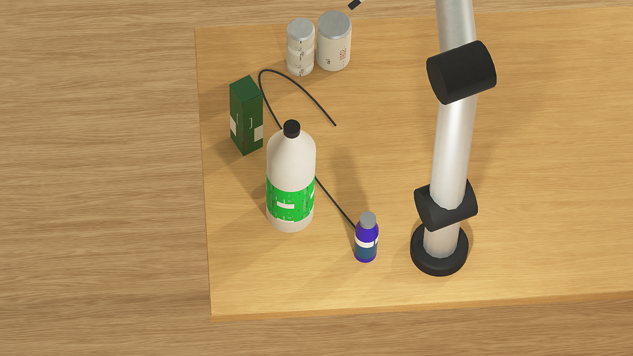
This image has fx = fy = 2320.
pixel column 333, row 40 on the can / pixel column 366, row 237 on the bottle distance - 0.4 meters
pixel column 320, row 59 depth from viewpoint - 4.5 meters
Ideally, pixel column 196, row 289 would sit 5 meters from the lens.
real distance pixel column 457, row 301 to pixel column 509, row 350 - 0.7 meters
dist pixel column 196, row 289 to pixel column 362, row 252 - 0.8 meters
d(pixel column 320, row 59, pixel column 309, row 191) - 0.4 meters
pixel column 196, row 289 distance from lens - 4.9 meters
